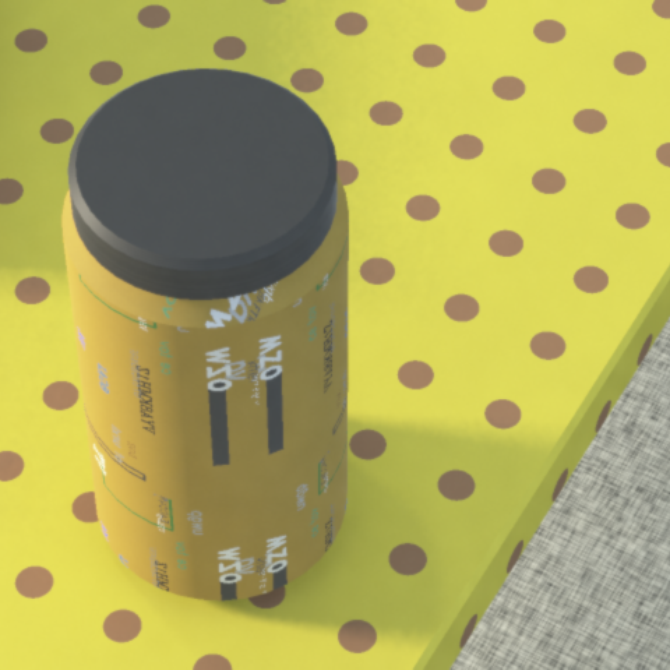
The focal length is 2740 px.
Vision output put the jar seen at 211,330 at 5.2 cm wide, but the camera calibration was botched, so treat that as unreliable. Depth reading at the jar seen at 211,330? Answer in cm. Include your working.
Actual size ≈ 6.8 cm
Edges: (76, 334), (346, 334)
Size in pixels = 346 - 76 = 270 px
Distance = focal length × actual size / size in pixels = 2740 × 6.8 / 270 = 69.0 cm
